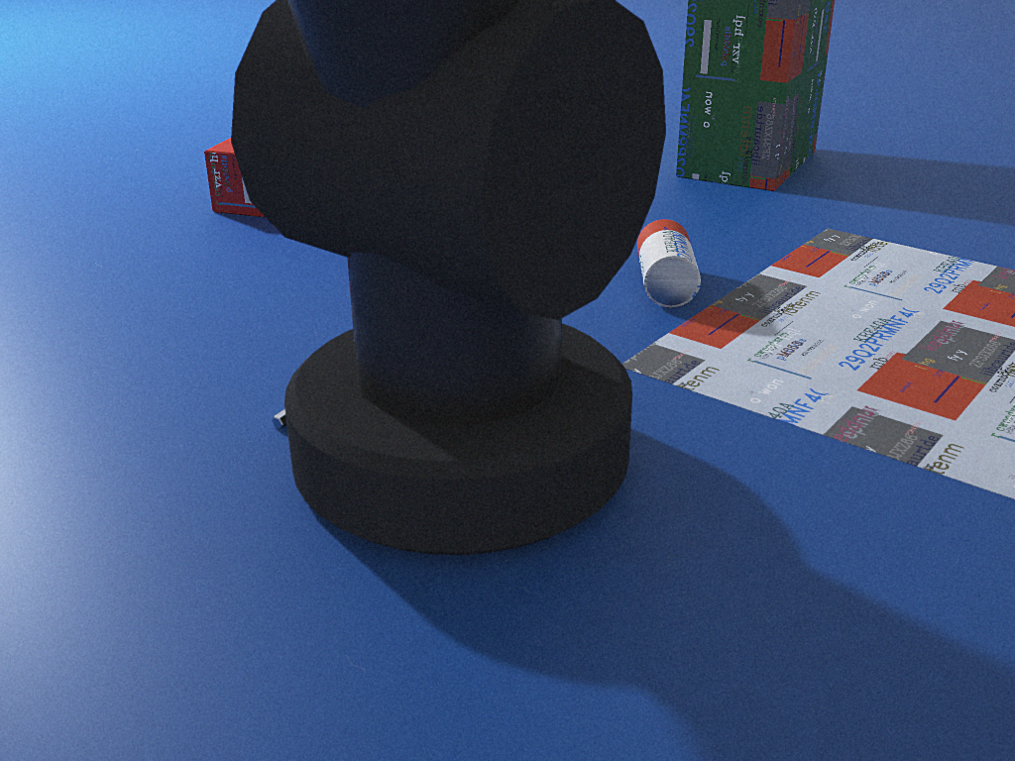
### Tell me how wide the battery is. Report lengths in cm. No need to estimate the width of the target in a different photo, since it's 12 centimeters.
roughly 2.5 centimeters

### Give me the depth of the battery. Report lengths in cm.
Approximately 49.5 centimeters.

